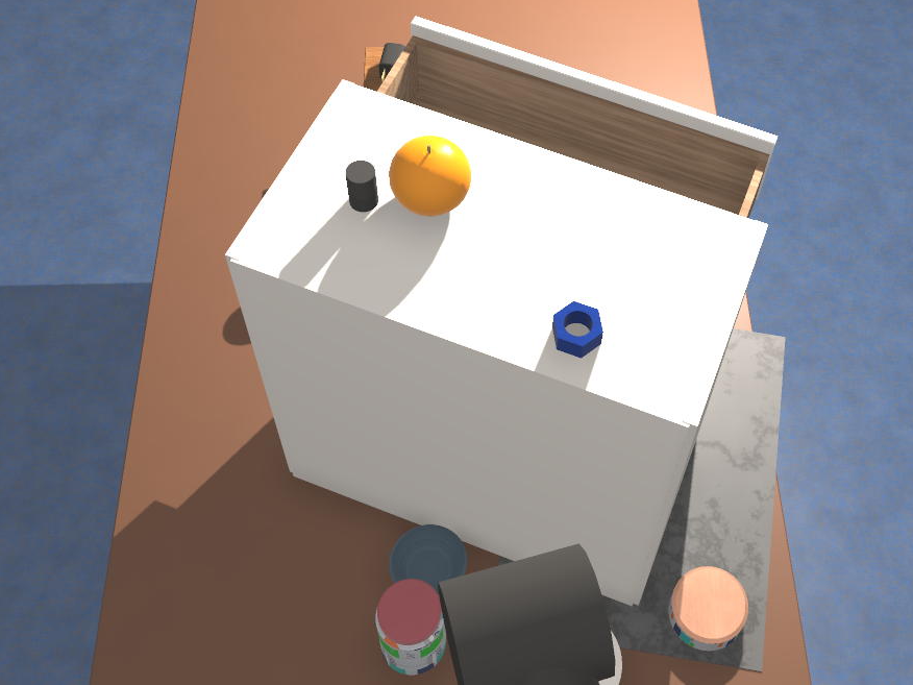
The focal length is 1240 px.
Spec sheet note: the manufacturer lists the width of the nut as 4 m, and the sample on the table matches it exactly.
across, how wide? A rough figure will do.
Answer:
That 4 m doesn't fit this picture. I'd estimate 4 centimeters.
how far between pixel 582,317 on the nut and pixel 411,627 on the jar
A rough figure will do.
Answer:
approx. 41 centimeters
